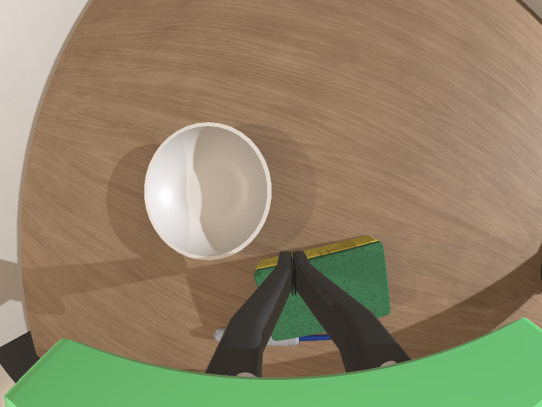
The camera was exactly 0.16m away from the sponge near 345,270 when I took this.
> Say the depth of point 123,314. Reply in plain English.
The depth is 0.215m.
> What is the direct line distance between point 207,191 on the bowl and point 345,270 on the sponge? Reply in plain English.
0.123m
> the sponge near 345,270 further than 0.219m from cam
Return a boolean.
false
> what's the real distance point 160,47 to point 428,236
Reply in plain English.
Straight line: 0.318m.
